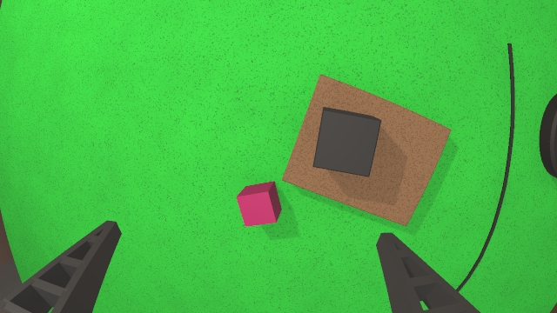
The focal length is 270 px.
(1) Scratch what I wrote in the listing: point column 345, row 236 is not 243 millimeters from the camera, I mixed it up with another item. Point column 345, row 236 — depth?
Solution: Roughly 228 millimeters.
